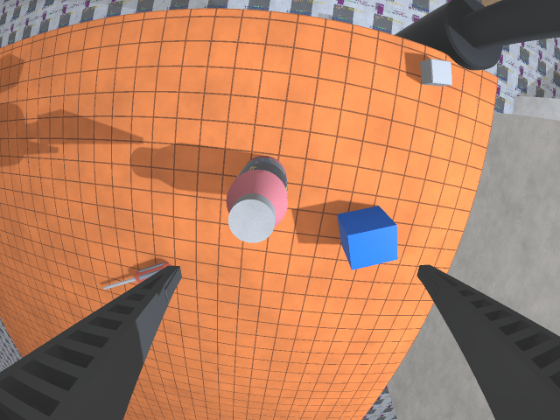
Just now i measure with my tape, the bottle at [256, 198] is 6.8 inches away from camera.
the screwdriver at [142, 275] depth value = 12.4 inches
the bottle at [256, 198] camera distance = 6.8 inches
